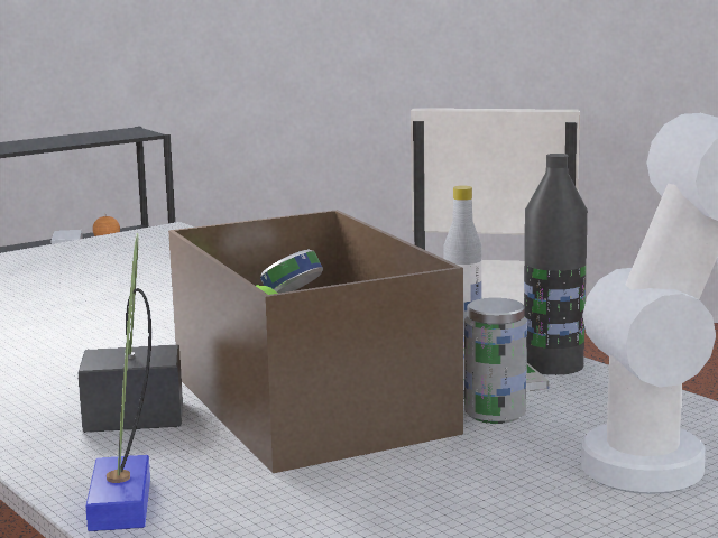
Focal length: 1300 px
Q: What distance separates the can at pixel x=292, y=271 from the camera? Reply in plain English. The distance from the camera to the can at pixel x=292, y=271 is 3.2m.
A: Based on your figure, 3.2m.
